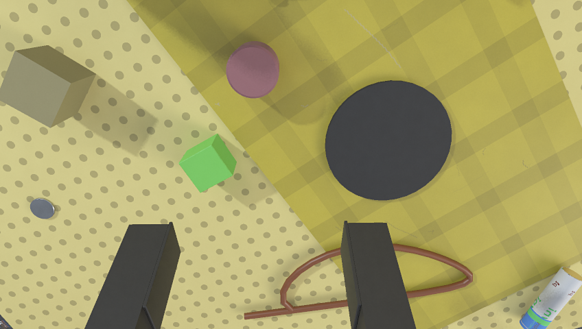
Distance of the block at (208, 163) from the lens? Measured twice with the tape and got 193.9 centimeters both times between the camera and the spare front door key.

~26.2 centimeters

